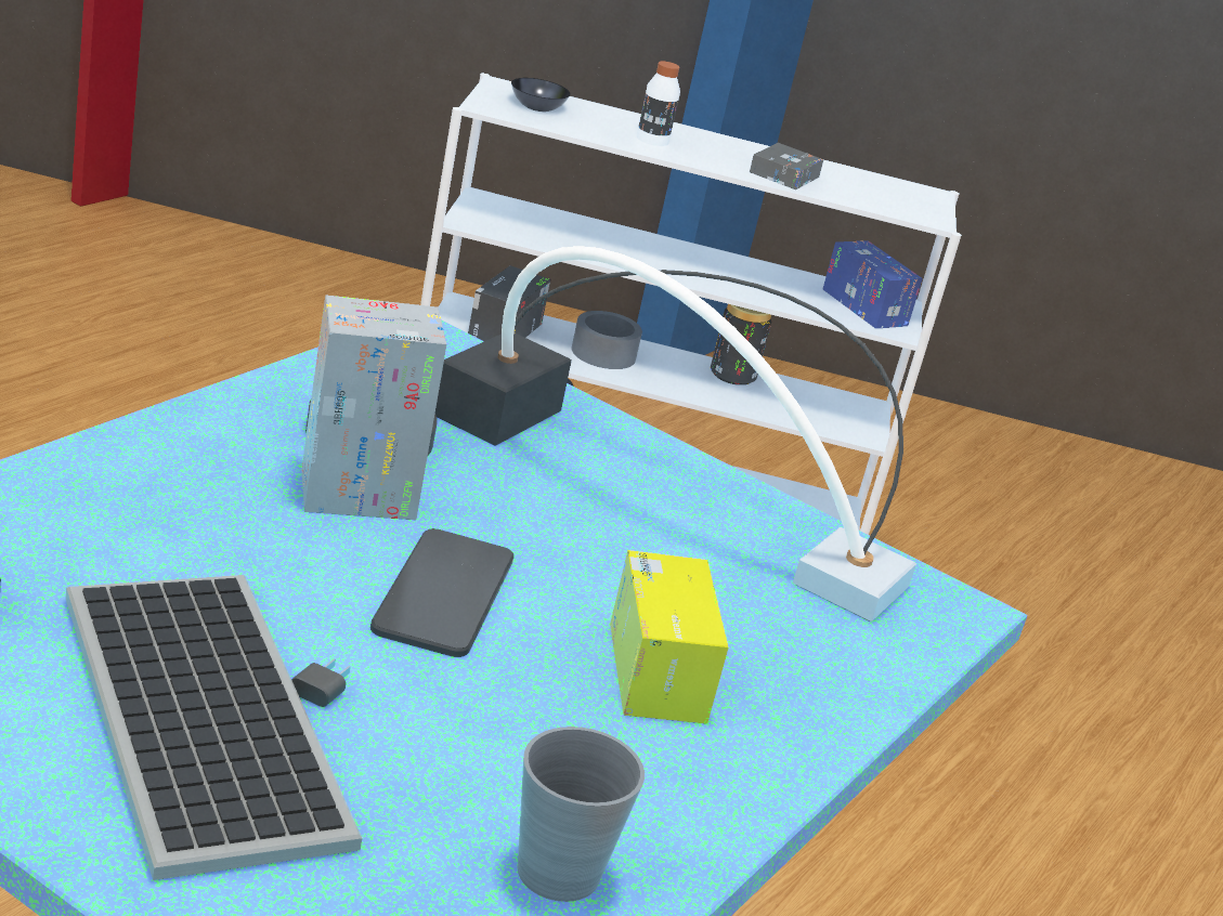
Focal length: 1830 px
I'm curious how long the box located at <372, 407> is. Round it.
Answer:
18 centimeters.
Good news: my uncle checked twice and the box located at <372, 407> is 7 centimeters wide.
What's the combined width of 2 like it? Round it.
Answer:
14 centimeters.
